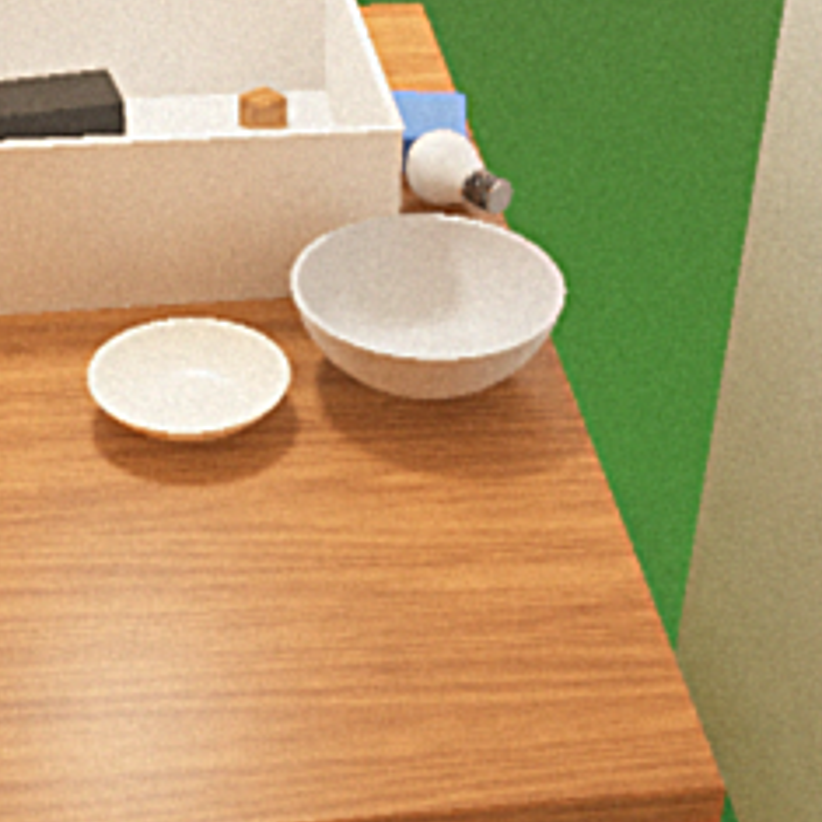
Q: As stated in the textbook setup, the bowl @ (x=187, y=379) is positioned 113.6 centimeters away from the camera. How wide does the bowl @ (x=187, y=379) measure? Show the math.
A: Distance ≈ 113.6 cm (given)
Edges: (89, 379), (285, 379)
Span in the image = 285 − 89 = 196 px
Focal length ≈ 1890 px
Actual span = distance × span in the image / focal length = 113.6 × 196 / 1890 = 11.8 cm
